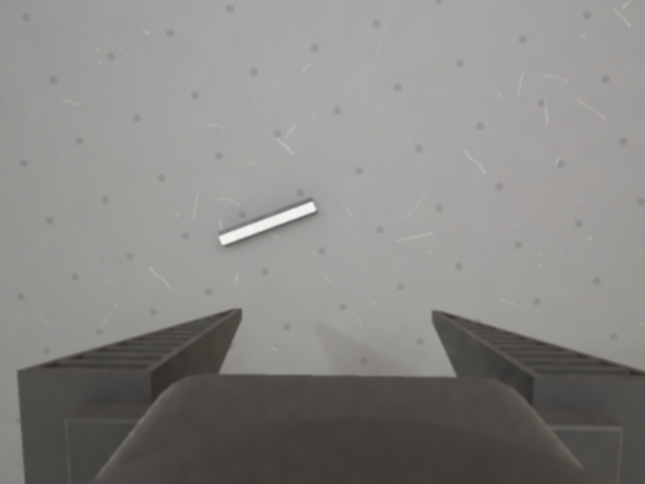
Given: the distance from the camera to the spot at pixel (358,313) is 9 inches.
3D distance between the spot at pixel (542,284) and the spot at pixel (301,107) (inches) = 5.9
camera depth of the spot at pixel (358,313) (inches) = 9
